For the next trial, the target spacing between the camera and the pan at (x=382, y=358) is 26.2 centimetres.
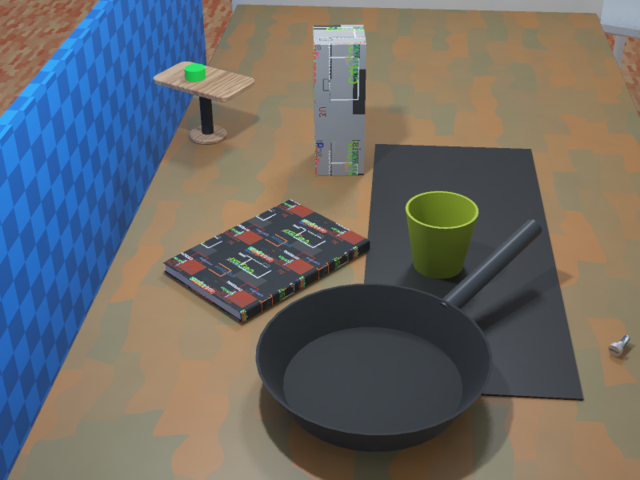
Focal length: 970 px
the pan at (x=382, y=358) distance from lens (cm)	104.3
